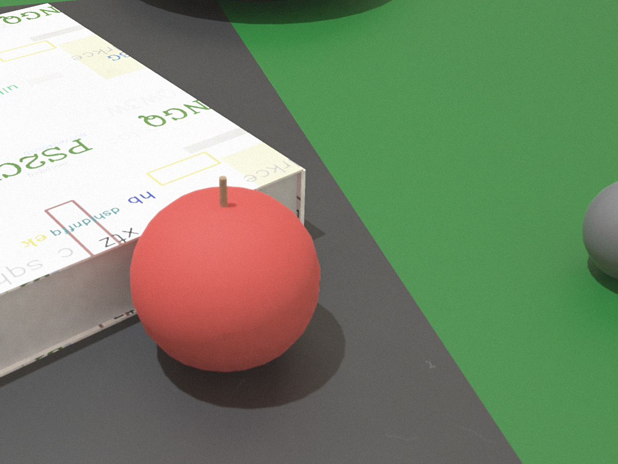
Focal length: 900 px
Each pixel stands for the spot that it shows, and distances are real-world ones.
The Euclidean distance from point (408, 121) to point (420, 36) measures 0.109 metres.
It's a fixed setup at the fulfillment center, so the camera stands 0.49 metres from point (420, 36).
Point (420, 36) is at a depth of 0.49 metres.
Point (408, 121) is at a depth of 0.41 metres.
